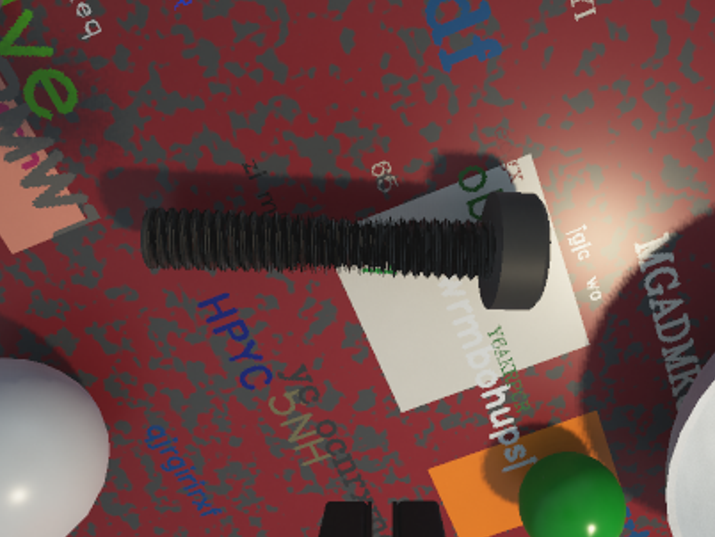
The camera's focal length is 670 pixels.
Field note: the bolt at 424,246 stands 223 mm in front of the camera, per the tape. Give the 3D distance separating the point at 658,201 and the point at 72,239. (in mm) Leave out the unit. 217
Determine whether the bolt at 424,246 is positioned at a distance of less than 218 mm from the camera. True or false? false
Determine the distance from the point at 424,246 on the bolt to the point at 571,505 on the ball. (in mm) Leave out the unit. 118
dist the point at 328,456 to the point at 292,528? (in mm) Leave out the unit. 43
